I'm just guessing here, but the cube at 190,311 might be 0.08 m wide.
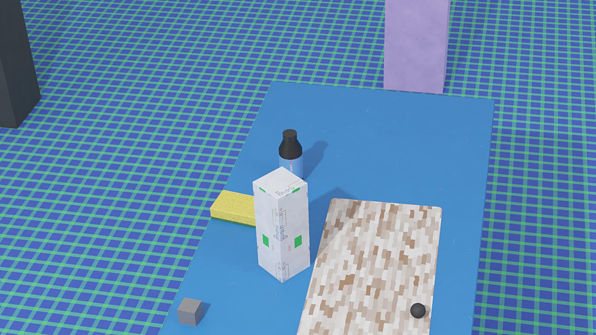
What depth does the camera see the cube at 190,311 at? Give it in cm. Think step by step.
Real size ≈ 4.6 cm
Opposite edges: (177, 309), (202, 314)
Size in the image = √((202 − 177)² + (314 − 309)²) = 25 px
Focal length ≈ 990 px
Depth = focal length × real size ÷ size in the image = 990 × 4.6 ÷ 25 = 182.2 cm
